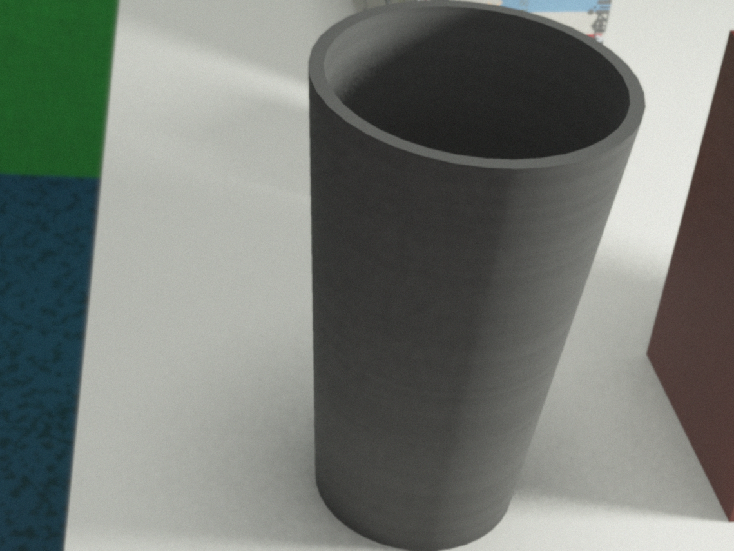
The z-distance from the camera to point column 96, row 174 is 47 inches.
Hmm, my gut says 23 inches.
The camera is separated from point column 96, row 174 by 47 inches.
